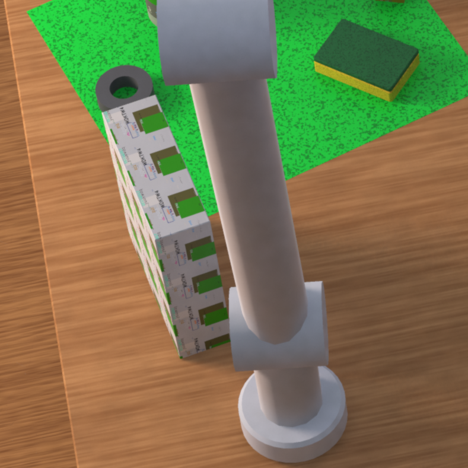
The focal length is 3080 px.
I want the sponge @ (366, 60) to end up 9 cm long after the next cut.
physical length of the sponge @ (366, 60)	10 cm
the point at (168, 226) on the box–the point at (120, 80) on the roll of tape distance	41 cm
